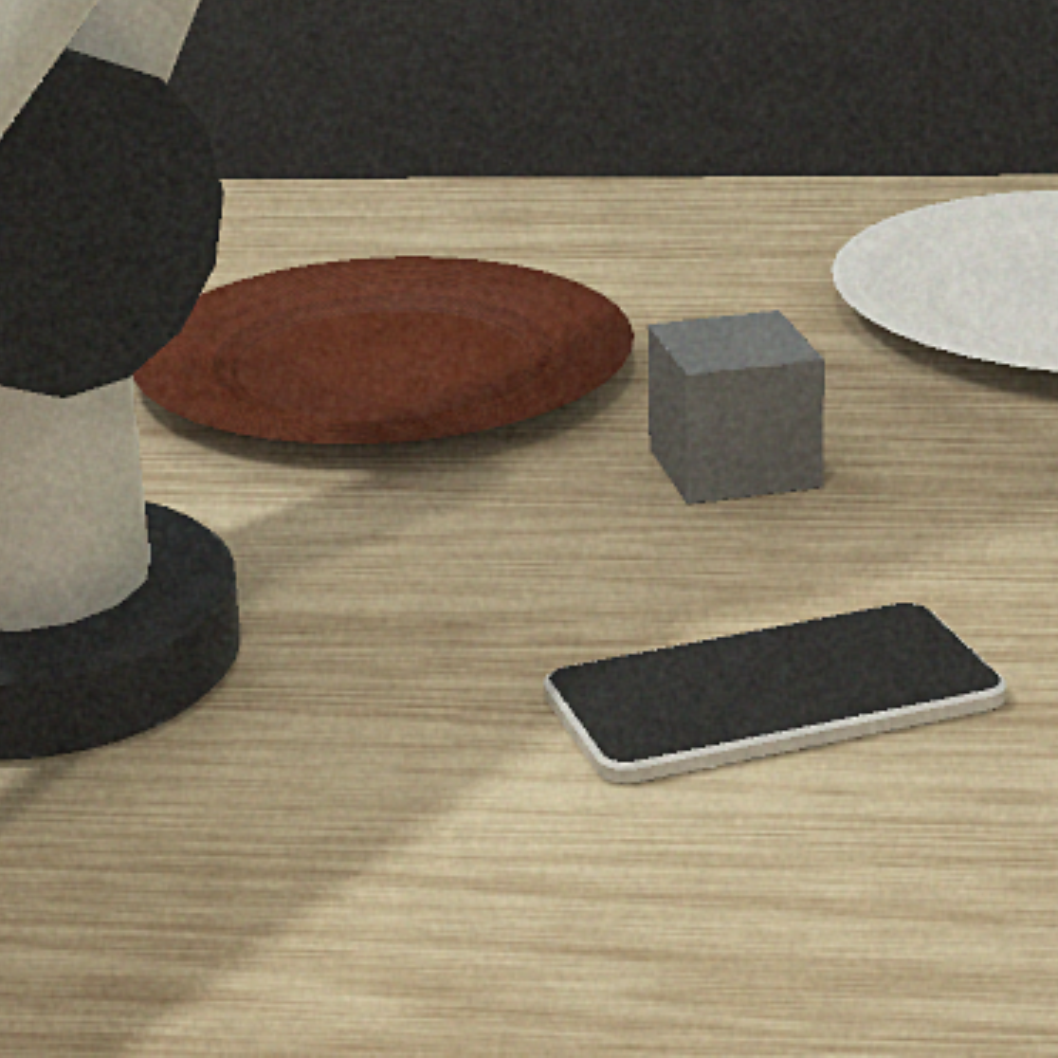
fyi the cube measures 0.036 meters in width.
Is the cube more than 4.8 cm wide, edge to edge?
no
